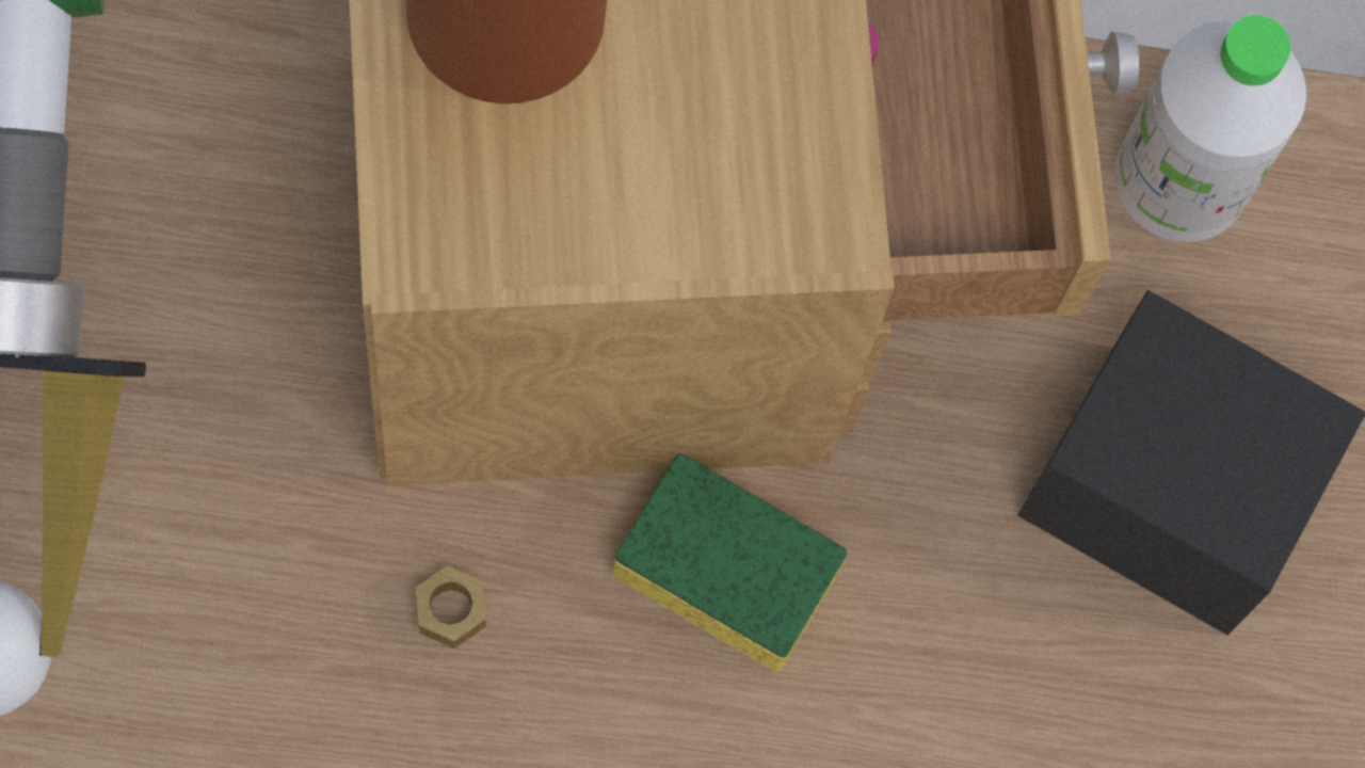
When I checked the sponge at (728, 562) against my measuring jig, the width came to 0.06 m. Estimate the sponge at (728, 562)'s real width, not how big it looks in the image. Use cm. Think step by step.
Real size = 6.0 cm (as stated)
Answer: 6.0 cm
